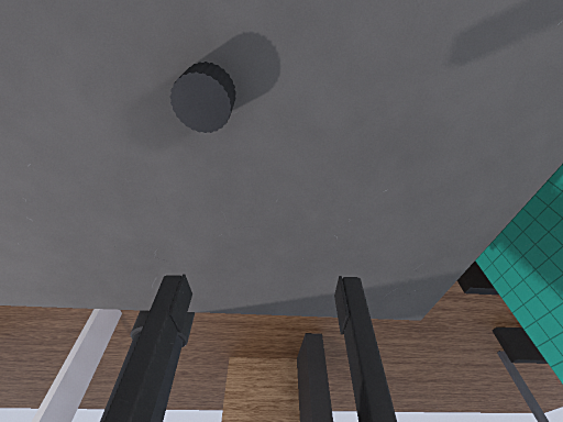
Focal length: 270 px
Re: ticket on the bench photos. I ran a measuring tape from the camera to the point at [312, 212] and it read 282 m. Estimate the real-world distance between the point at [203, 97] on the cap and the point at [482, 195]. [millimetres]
278 mm.

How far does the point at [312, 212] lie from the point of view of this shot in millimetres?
I think there's been a mix-up: it looks like 282 mm, not 282 m.

